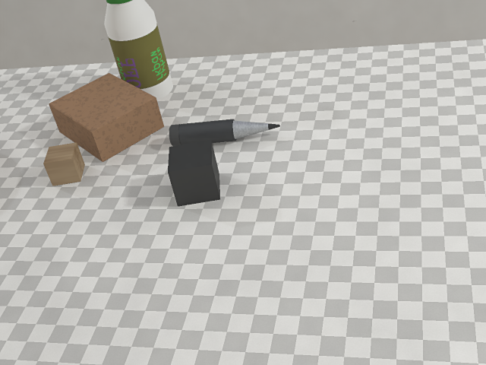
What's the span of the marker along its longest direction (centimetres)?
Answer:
8.9 cm, roughly.
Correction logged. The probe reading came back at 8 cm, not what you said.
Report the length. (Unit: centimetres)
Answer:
You said it's 8 cm.
